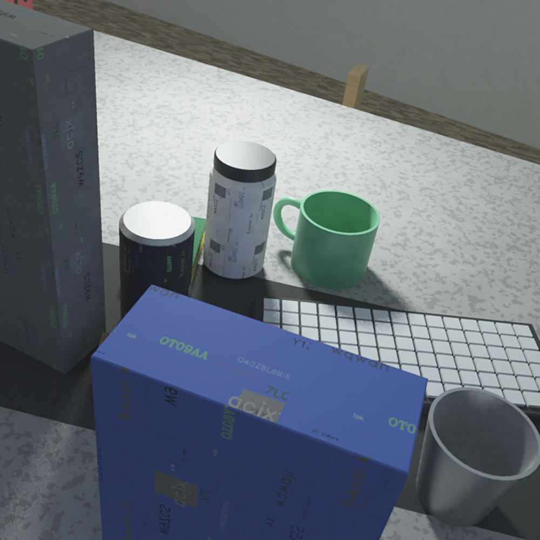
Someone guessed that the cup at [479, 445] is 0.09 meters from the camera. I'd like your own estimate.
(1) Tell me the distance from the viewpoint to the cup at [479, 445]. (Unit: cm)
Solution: 51.8 cm
